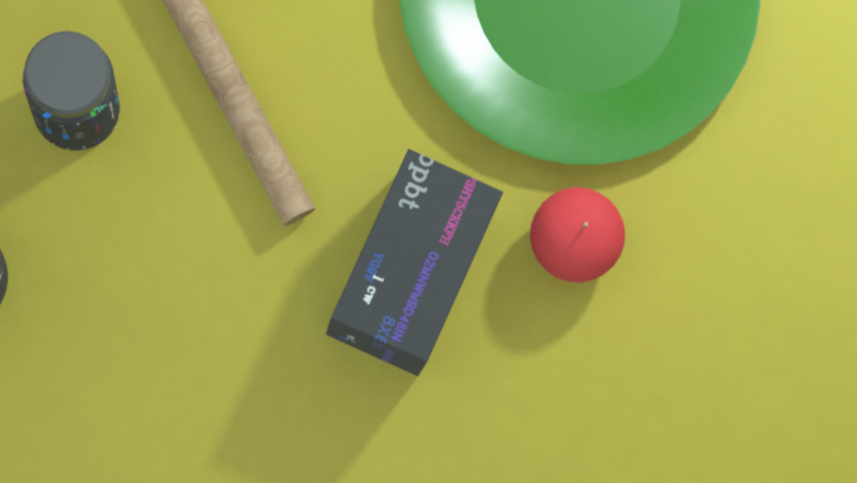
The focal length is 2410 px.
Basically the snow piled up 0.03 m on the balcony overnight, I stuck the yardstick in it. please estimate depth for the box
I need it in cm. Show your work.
Actual size ≈ 6.9 cm
Opposite edges: (366, 241), (461, 284)
Size in the image = √((461 − 366)² + (284 − 241)²) = 104 px
Depth = focal length × actual size / size in the image = 2410 × 6.9 / 104 = 159.9 cm
